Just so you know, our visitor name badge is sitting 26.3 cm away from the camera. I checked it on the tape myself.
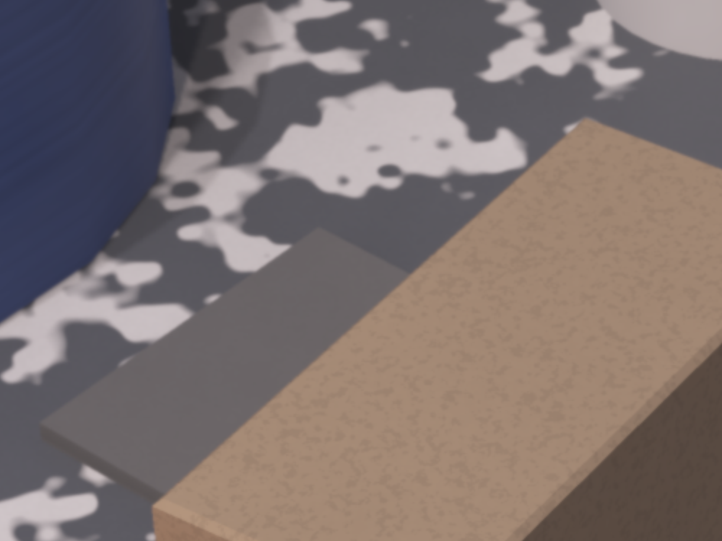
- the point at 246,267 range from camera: 61.6 cm
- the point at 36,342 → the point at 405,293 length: 13.7 cm
